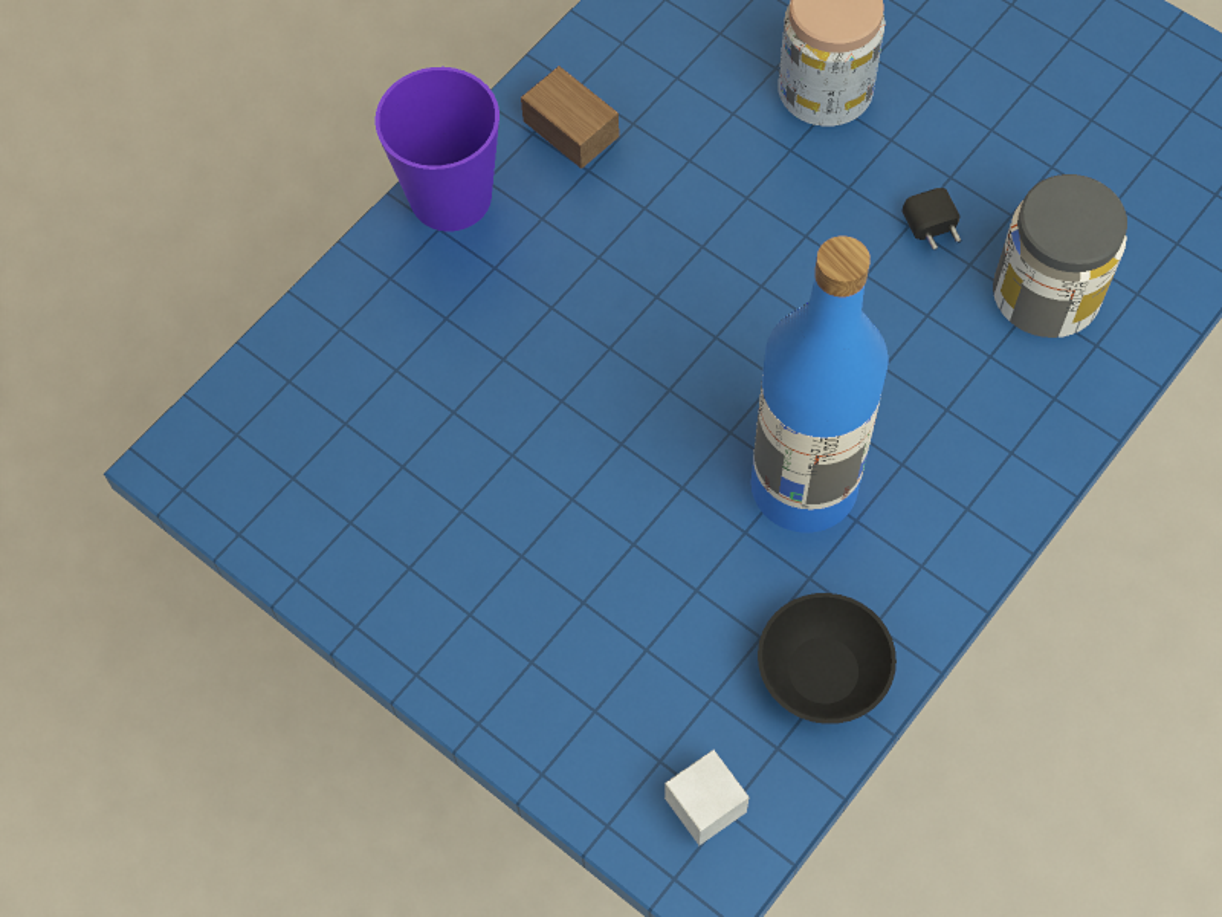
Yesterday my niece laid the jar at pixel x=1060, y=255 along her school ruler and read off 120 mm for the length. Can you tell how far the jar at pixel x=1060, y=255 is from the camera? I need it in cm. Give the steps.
True span = 12.0 cm (as stated)
Endpoints: (1035, 333), (1086, 178)
Span in the image = sqrt((1086 - 1035)**2 + (333 - 178)**2) = 163 px
Focal length ~ 1890 px
Distance from the camera = focal length * true span / span in the image = 1890 * 12.0 / 163 = 139.1 cm
